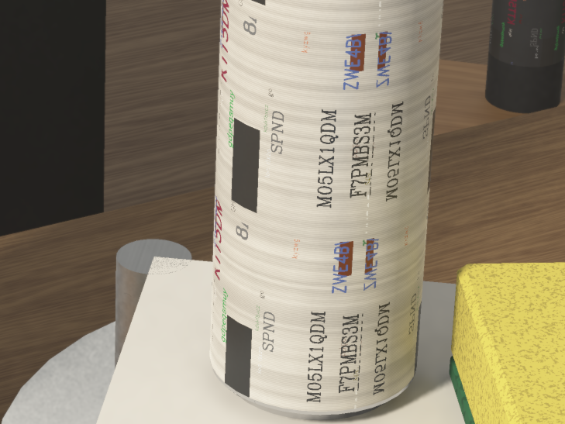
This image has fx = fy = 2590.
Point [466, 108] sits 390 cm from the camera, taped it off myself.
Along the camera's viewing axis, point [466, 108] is 390 cm out.
